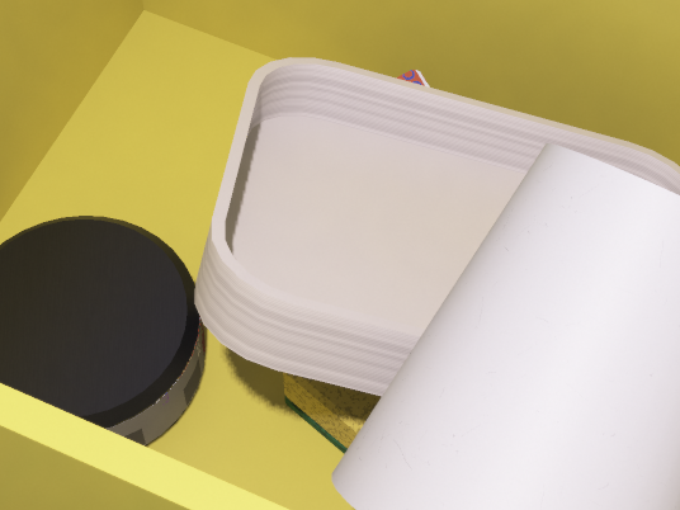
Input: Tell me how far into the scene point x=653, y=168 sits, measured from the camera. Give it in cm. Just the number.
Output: 50
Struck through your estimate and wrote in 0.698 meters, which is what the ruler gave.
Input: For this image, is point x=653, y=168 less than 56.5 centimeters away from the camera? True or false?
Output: False
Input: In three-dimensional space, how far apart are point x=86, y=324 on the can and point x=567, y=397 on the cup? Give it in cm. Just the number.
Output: 30.7
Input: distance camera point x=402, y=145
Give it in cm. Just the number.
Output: 70.3
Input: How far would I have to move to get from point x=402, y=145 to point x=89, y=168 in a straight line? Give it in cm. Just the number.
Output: 20
